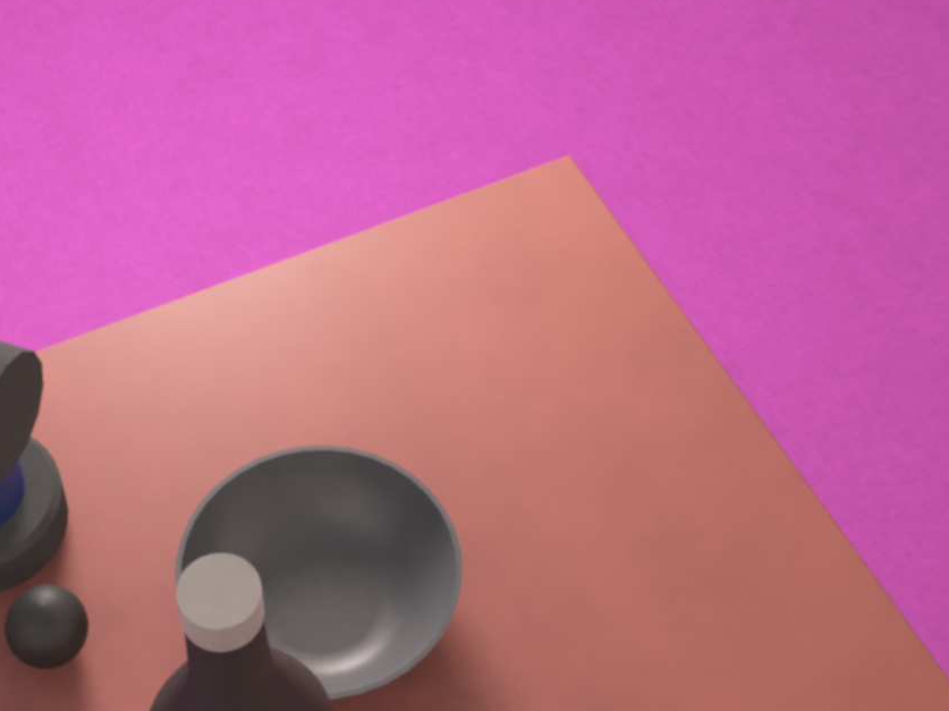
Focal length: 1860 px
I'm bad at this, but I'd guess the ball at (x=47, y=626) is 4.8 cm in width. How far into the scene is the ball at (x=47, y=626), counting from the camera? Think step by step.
Actual size: about 4.1 cm
Opposite edges: (5, 626), (87, 626)
Apparent size = 87 - 5 = 82 px
Distance = focal length * actual size / apparent size = 1860 * 4.1 / 82 = 93.0 cm
